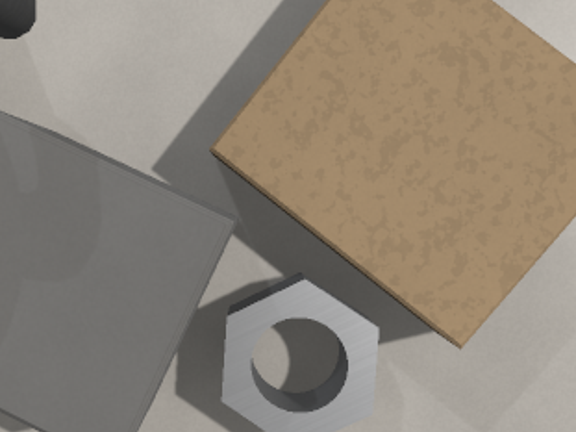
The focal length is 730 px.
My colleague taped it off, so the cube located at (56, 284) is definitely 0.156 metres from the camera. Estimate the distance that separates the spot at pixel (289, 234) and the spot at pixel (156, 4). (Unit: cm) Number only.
7.9
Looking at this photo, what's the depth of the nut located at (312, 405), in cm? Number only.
20.5
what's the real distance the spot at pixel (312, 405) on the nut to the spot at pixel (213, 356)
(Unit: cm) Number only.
3.4
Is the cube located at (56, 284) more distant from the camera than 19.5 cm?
Nope.
